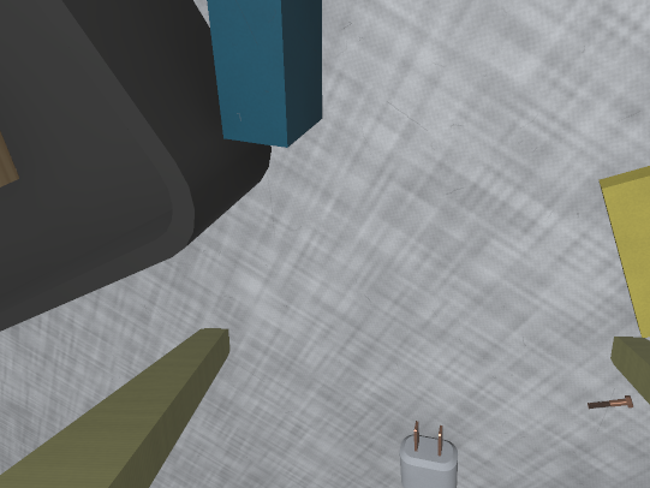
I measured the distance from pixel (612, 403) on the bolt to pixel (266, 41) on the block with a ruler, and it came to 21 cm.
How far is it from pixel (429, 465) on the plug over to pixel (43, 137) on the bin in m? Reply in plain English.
Straight-line distance, pixel (429, 465) on the plug to pixel (43, 137) on the bin: 0.257 meters.

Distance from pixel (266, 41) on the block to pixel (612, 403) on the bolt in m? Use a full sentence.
The direct distance between pixel (612, 403) on the bolt and pixel (266, 41) on the block works out to 0.21 meters.

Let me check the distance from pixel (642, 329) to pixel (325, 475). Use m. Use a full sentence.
Taking depth into account, pixel (642, 329) and pixel (325, 475) are 0.225 meters apart.

